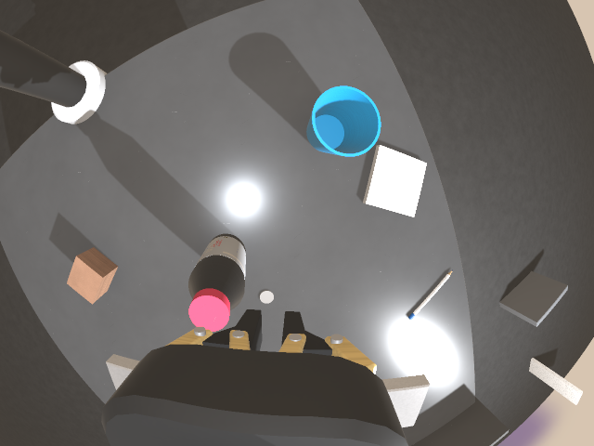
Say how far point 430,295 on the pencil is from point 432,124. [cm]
115.4 cm

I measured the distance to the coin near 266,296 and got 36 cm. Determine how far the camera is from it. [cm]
36 cm

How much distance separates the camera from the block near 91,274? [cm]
27 cm

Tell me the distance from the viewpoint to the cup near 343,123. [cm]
33.1 cm

